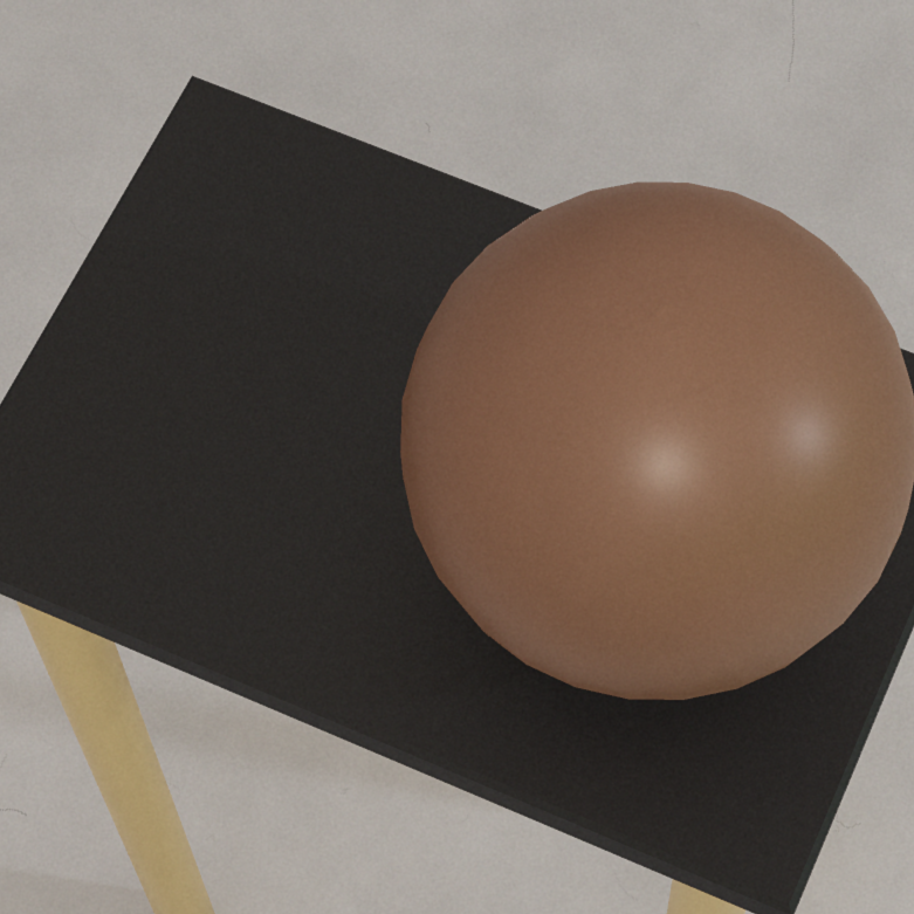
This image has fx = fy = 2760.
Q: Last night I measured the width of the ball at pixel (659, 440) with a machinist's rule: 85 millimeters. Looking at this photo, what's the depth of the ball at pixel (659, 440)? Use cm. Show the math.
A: True size: about 8.5 cm, as given
Edges: (425, 333), (892, 548)
Apparent size = sqrt((892 - 425)^2 + (548 - 333)^2) = 514 px
Distance from the camera = focal length * true size / apparent size = 2760 * 8.5 / 514 = 45.6 cm
